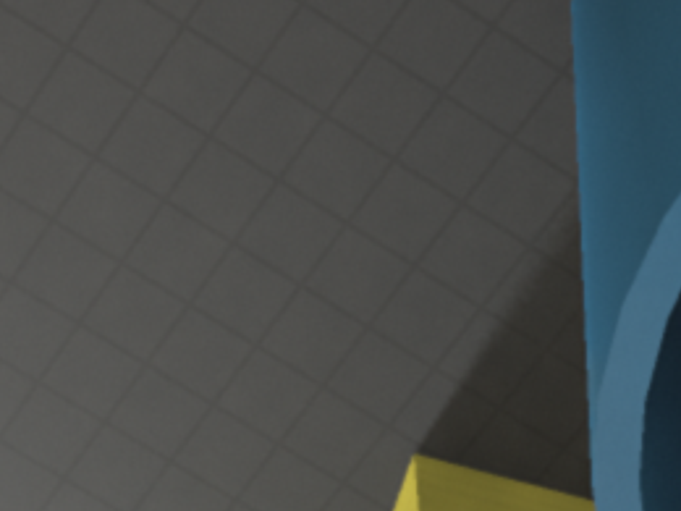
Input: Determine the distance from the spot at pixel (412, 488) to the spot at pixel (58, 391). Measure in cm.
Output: The distance is about 4.7 centimeters.
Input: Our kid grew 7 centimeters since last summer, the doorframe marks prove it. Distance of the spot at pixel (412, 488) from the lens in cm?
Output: Its depth is about 24.9 centimeters.
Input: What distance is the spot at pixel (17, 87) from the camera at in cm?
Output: The depth is 23.4 centimeters.
